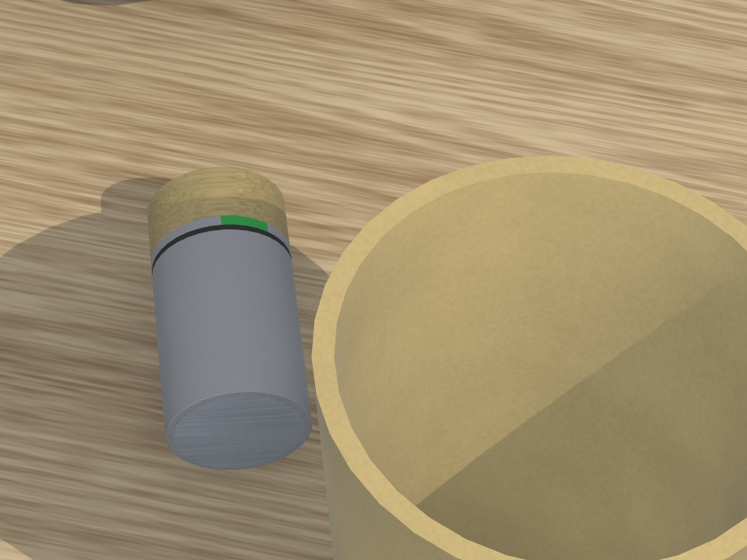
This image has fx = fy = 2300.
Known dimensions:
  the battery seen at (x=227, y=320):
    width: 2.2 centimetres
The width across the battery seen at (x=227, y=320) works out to 2.2 centimetres.
